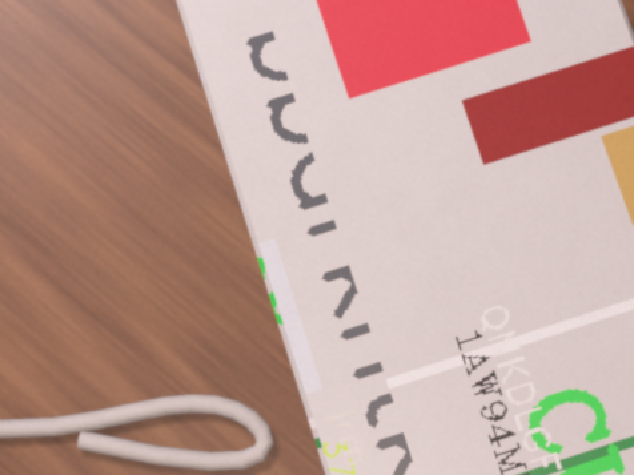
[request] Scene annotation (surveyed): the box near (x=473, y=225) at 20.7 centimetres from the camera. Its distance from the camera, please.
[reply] Relative to the camera, the box near (x=473, y=225) sits at a depth of 20.7 centimetres.
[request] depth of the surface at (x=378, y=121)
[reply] The depth at the surface at (x=378, y=121) is 20.9 centimetres.
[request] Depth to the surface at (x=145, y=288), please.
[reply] The surface at (x=145, y=288) is at a depth of 27.7 centimetres.
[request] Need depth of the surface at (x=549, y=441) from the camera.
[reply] The depth of the surface at (x=549, y=441) is 20.4 centimetres.
